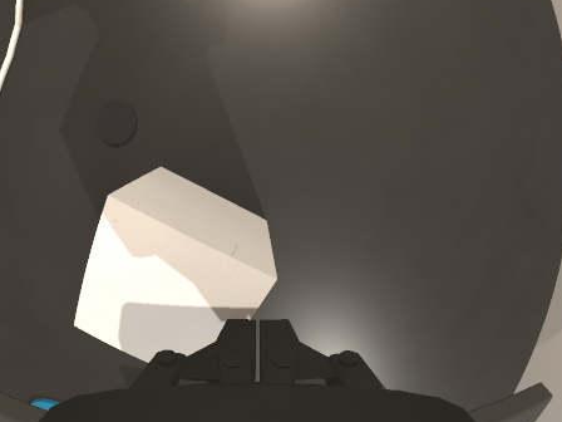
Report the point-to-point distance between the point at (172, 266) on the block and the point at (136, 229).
15 millimetres
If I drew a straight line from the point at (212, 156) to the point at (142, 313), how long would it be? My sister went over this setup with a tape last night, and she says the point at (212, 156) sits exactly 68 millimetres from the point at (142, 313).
68 millimetres
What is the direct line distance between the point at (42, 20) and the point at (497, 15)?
235 millimetres
